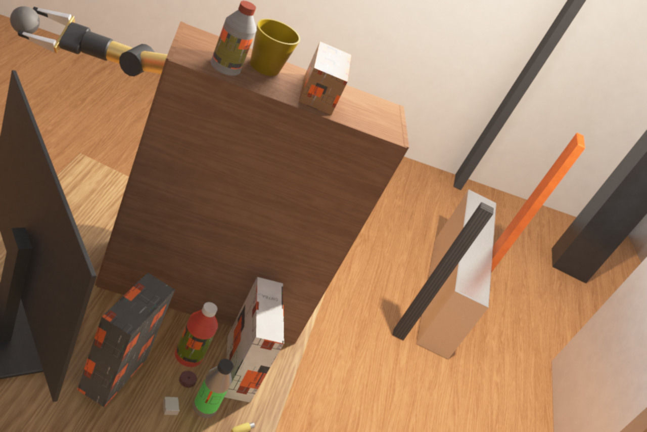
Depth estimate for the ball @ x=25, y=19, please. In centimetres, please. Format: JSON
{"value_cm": 179}
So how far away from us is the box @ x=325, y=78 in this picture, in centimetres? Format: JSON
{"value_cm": 143}
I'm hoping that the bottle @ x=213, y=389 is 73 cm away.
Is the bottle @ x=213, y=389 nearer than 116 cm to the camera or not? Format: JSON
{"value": false}
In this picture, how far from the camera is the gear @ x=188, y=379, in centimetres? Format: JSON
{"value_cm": 165}
